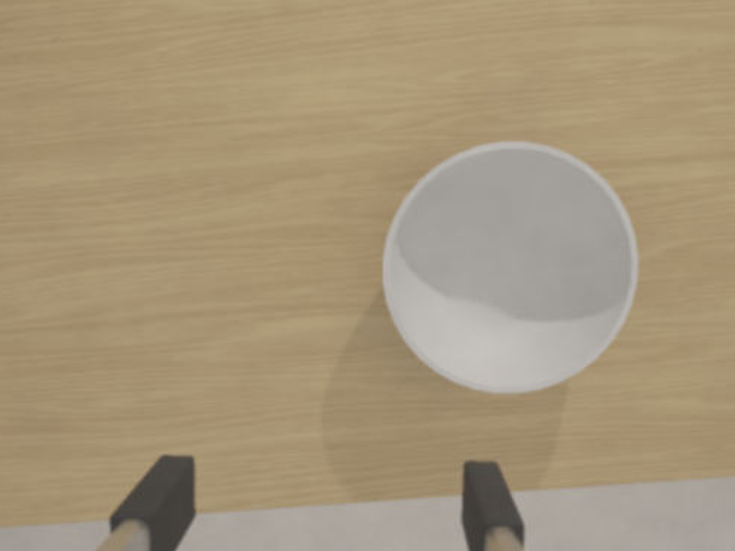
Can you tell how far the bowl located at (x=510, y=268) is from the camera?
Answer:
11.9 in
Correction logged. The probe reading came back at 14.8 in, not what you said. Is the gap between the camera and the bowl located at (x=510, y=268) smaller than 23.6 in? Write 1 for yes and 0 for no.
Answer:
1
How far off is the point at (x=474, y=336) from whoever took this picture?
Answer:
14.9 in
